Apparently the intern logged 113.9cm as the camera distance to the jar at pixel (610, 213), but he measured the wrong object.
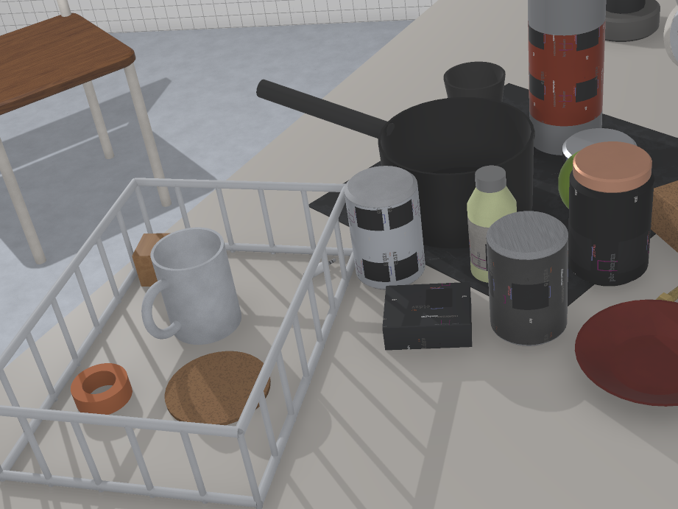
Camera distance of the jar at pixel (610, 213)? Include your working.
Actual size ≈ 14.2 cm
Edge pixels: (610, 286), (612, 141)
Size in pixels = sqrt((612 - 610)^2 + (286 - 141)^2) = 145 px
Focal length ≈ 1010 px
Distance = focal length * actual size / size in pixels = 1010 * 14.2 / 145 = 98.9 cm
